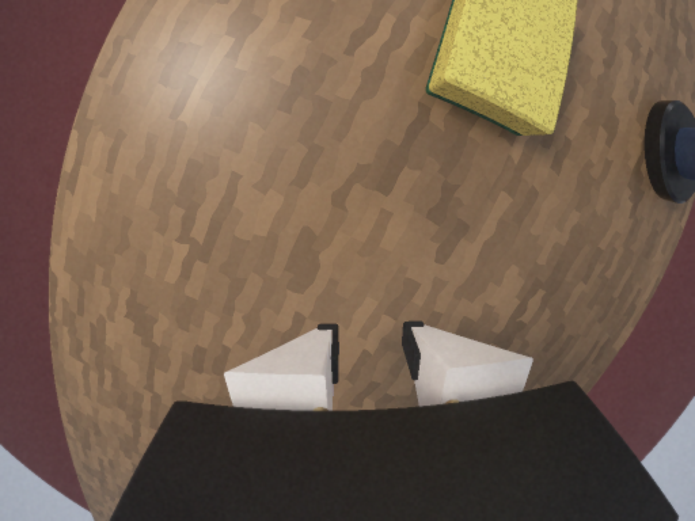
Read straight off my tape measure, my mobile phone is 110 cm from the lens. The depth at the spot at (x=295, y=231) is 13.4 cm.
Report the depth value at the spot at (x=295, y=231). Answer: 13.4 cm
